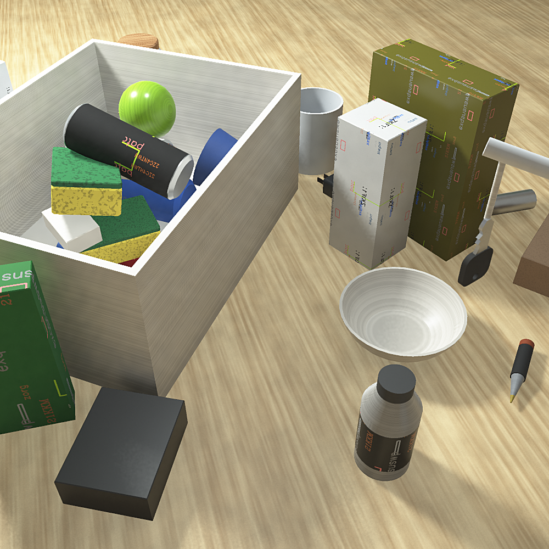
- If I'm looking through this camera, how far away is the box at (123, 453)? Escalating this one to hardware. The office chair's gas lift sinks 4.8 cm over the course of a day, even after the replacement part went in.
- 55 cm
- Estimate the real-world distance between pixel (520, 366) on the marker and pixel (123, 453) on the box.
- 39 cm
